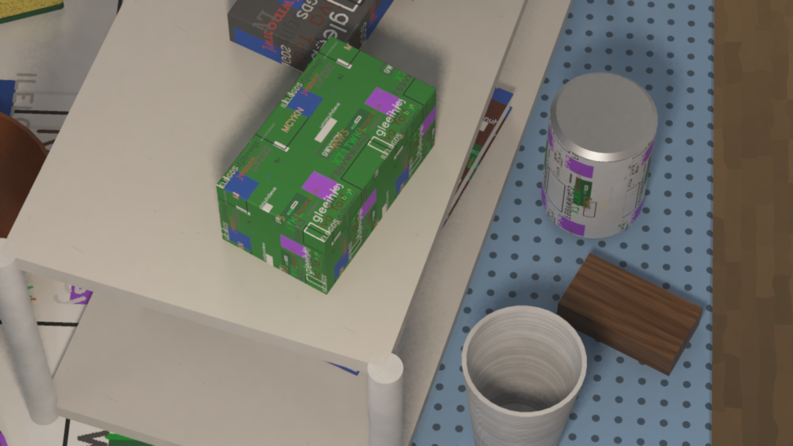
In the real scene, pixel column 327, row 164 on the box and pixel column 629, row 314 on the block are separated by 0.3m, point to point.
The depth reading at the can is 1.5m.
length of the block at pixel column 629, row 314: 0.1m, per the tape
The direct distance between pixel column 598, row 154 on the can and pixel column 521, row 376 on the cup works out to 0.2m.
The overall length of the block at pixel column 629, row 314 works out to 0.1m.
